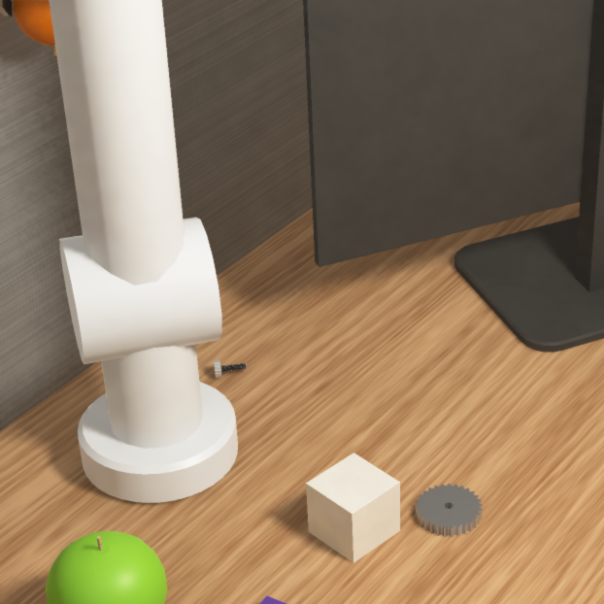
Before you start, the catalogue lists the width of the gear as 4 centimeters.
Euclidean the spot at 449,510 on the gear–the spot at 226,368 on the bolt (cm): 21
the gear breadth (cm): 4
